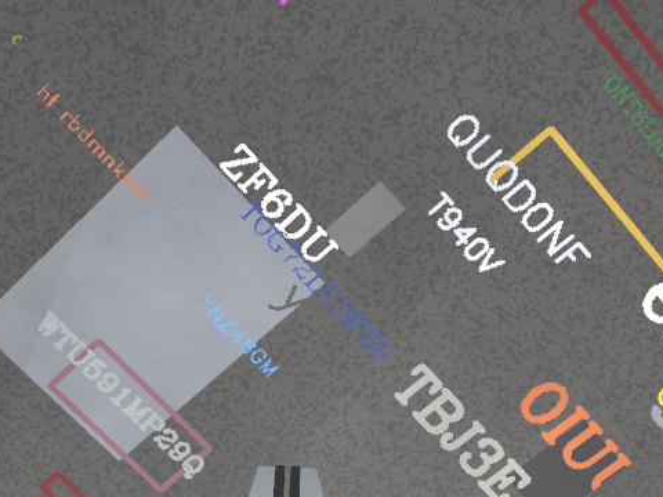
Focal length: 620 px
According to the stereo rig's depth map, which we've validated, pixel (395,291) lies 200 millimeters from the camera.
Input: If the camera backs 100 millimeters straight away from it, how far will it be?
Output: That would be 300 millimeters.
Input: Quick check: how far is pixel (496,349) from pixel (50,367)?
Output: The 3D distance between pixel (496,349) and pixel (50,367) comes to 149 millimeters.
